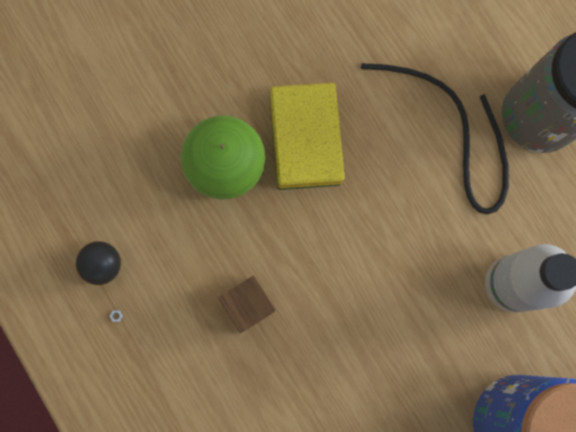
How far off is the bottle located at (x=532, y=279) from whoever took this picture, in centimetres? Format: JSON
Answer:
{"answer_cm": 66.7}
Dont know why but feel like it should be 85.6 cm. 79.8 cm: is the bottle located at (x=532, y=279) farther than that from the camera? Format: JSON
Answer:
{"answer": false}
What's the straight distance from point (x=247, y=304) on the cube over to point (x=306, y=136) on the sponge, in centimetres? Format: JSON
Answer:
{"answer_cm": 16.6}
